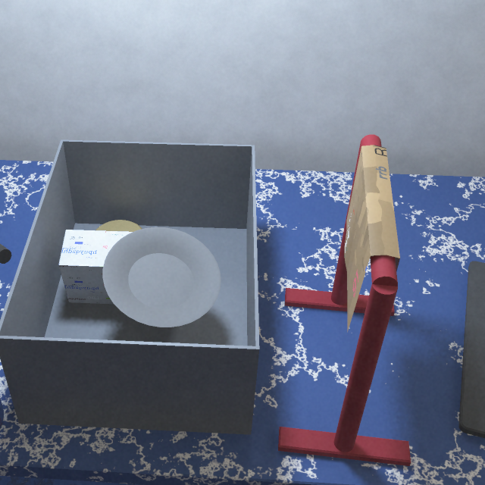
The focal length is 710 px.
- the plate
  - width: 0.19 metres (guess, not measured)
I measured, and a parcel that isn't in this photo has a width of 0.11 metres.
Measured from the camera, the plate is 0.97 metres away.
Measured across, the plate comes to 0.16 metres.
